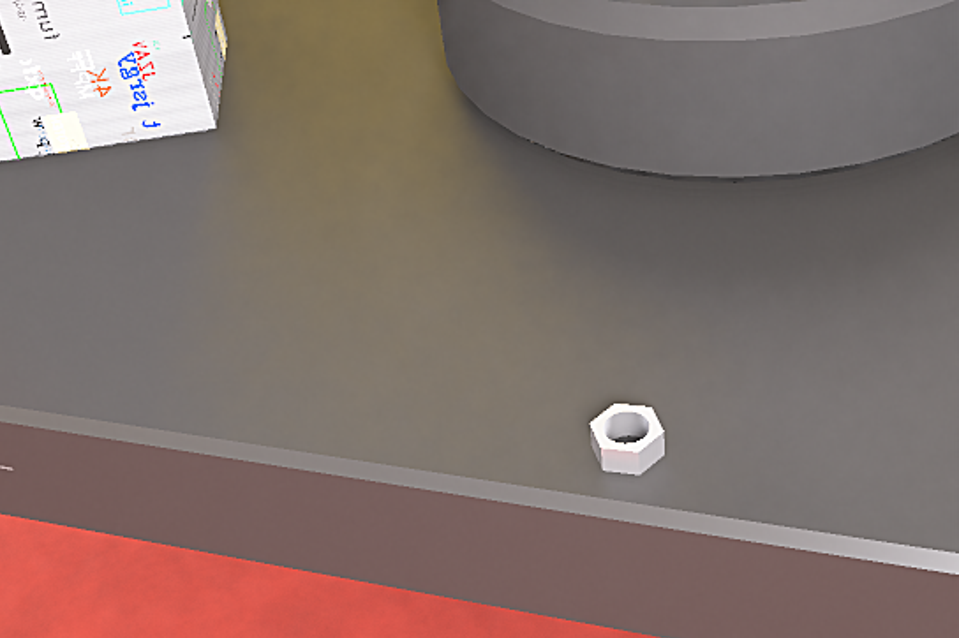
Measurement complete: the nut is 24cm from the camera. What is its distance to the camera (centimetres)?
That's 24cm.
